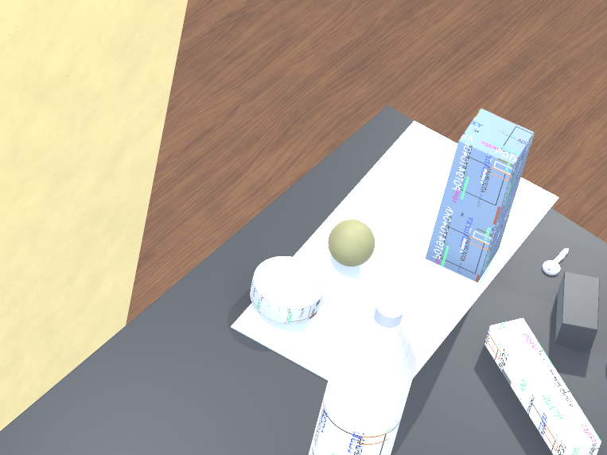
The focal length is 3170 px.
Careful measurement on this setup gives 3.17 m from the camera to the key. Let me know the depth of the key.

3.17 m.

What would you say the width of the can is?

Approximately 0.07 m.

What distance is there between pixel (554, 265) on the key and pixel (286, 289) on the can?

Approximately 0.29 m.

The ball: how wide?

Approximately 0.05 m.

